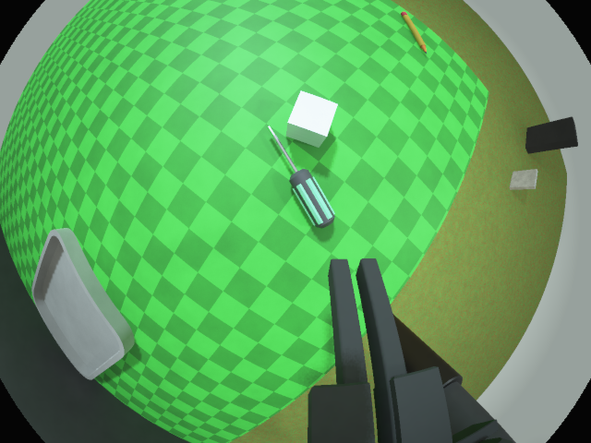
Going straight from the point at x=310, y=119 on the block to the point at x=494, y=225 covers 210.7 cm.
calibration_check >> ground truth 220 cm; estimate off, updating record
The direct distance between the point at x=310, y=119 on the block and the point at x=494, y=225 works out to 220 cm.
